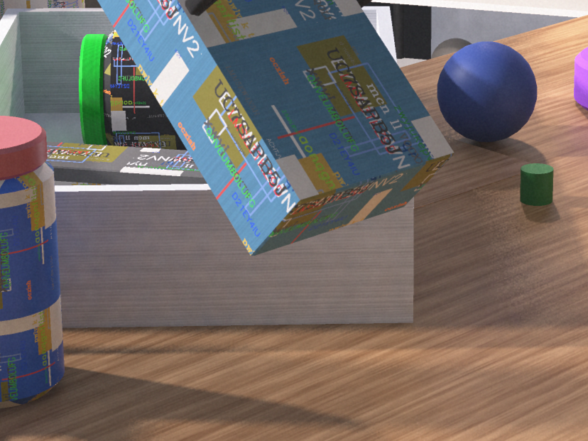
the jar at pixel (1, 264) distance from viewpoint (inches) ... 37.3
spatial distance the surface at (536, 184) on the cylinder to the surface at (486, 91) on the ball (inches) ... 4.2
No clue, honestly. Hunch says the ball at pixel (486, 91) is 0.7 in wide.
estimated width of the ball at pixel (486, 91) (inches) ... 2.5
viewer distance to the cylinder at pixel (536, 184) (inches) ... 49.2
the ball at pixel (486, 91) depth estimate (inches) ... 52.4
